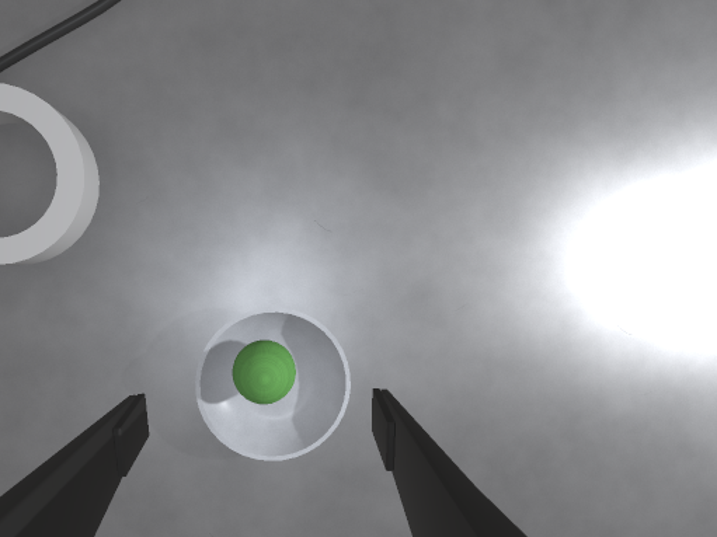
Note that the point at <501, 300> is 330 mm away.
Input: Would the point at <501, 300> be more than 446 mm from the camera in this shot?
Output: No
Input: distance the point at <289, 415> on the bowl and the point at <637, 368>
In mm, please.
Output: 255 mm
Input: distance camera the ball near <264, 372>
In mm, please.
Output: 248 mm
